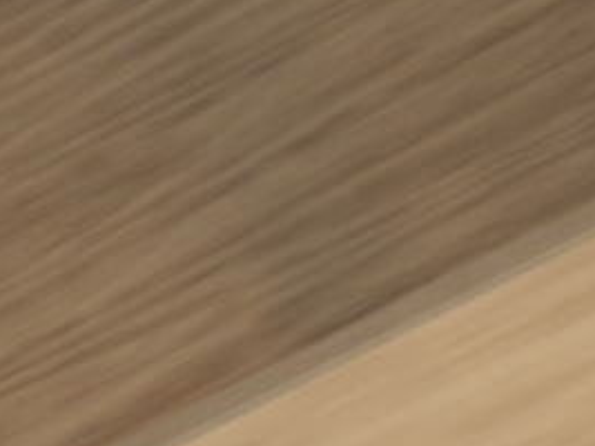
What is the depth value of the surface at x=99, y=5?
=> 1073 mm
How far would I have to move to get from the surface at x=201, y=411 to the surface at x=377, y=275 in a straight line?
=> 751 mm
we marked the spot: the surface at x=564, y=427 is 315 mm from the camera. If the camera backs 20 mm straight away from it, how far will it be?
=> 335 mm
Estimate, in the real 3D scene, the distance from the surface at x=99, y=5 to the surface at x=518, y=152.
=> 352 mm
